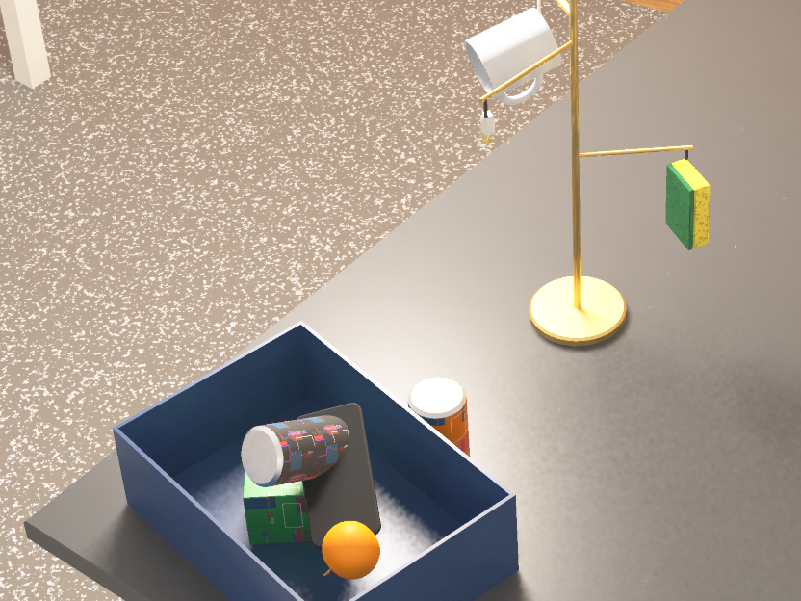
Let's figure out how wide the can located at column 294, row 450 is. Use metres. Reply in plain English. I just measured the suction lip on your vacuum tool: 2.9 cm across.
0.06 m wide.
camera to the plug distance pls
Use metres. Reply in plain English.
2.47 m, roughly.
